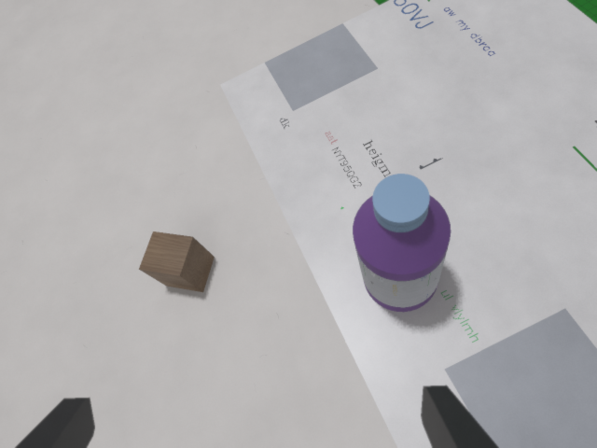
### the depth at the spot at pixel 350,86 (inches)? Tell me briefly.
The depth is 17.6 inches.

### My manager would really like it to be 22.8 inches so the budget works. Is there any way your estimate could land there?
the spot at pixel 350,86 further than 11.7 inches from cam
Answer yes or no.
yes

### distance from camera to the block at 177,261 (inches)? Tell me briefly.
I'd estimate 13.6 inches.

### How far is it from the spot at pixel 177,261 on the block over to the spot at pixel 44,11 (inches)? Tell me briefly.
approx 20.3 inches

